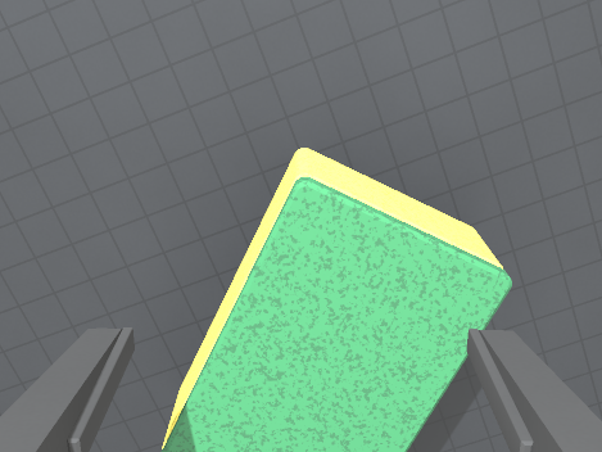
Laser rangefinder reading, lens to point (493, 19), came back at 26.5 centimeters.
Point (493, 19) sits 26.5 centimeters from the camera.
